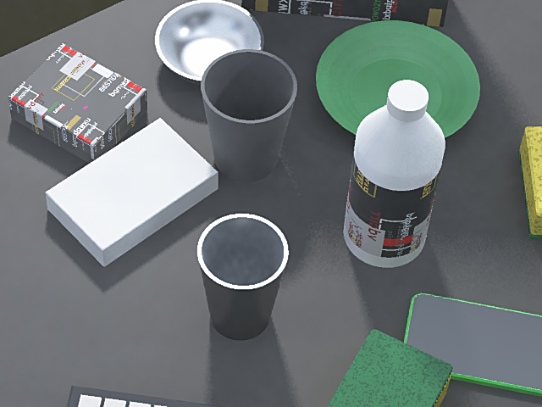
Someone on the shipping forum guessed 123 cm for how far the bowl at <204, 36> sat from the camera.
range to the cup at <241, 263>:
122 cm
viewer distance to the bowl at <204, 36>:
140 cm
